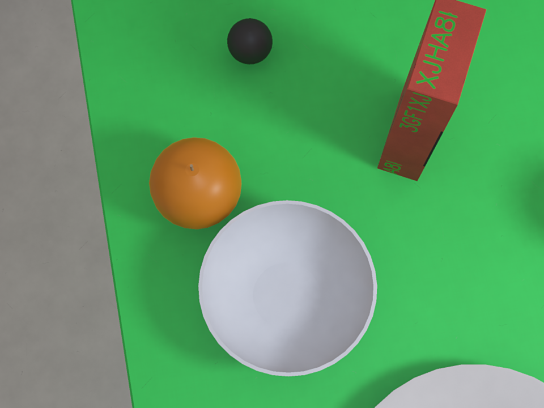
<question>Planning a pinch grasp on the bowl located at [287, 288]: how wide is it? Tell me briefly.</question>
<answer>148 millimetres</answer>
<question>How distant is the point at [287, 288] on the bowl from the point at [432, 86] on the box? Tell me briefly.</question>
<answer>Straight line: 233 millimetres.</answer>
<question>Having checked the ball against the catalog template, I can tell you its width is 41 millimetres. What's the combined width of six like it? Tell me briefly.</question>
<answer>That would be 246 millimetres.</answer>
